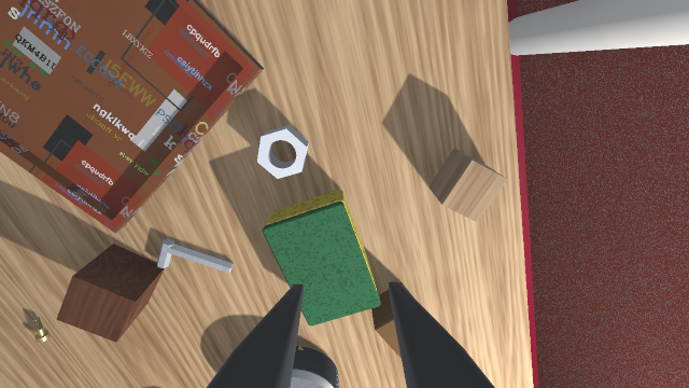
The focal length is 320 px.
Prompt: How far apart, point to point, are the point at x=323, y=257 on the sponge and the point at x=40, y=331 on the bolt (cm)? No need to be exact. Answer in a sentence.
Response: Going straight from the point at x=323, y=257 on the sponge to the point at x=40, y=331 on the bolt covers 27 cm.

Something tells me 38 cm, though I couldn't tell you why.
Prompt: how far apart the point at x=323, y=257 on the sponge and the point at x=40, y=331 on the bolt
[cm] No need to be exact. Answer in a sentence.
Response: The Euclidean distance from the point at x=323, y=257 on the sponge to the point at x=40, y=331 on the bolt measures 27 cm.

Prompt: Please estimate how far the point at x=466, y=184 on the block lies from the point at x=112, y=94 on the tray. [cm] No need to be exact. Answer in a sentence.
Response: Taking depth into account, the point at x=466, y=184 on the block and the point at x=112, y=94 on the tray are 25 cm apart.

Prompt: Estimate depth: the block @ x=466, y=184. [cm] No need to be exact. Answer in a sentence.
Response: In camera coordinates, the block @ x=466, y=184 has a depth of 22 cm.

